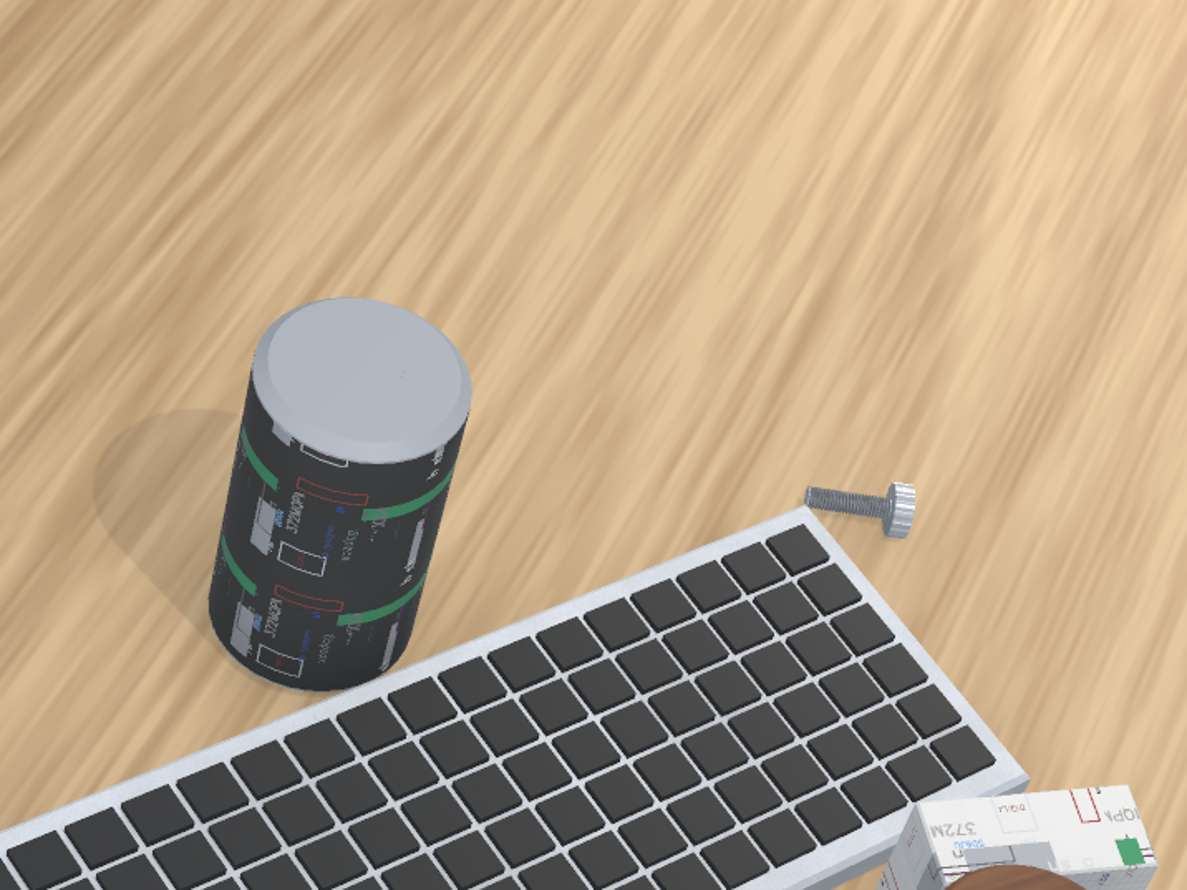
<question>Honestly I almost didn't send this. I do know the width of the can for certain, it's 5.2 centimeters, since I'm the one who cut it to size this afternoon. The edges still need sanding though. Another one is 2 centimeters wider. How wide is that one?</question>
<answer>7.2 centimeters</answer>
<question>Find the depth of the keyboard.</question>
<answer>86.2 centimeters</answer>
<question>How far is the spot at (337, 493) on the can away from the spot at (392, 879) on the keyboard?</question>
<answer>9.7 centimeters</answer>
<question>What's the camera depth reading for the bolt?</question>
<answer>98.9 centimeters</answer>
